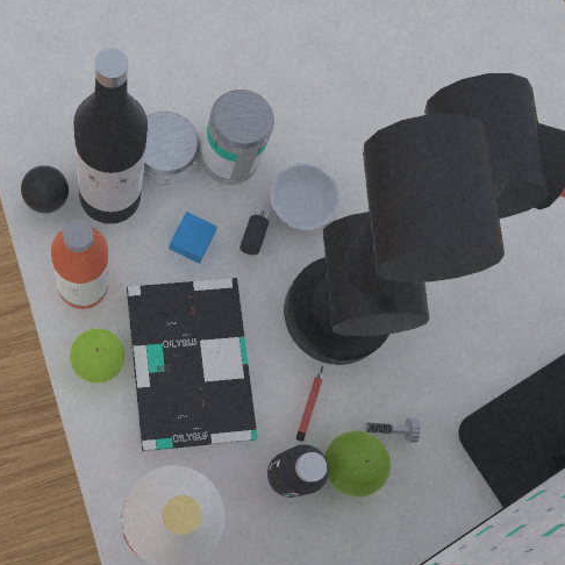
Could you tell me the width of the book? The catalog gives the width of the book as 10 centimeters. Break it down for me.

Physical span = 10.0 cm (your figure)
Answer: 10.0 cm
